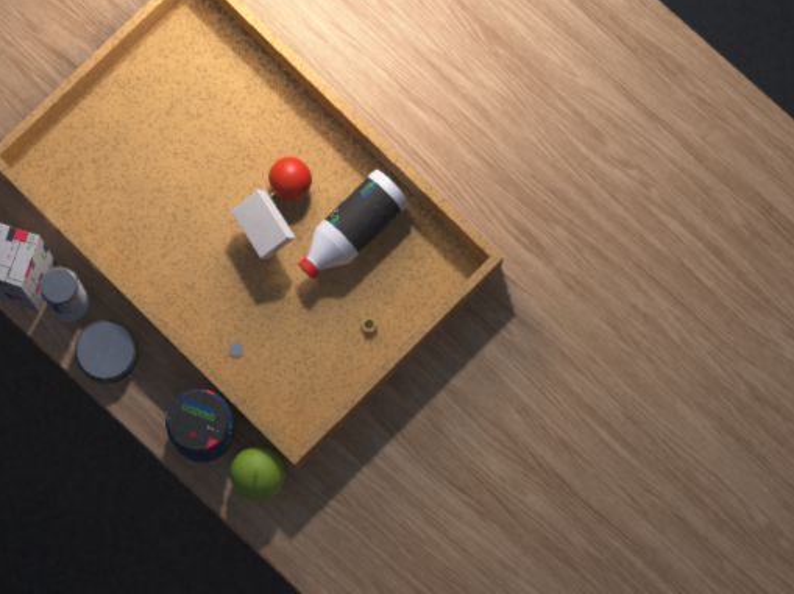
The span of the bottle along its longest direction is 0.17 m.
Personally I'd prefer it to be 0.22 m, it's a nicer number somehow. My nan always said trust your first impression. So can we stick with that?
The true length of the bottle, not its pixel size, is 0.17 m.
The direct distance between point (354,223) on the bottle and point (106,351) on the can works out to 0.38 m.
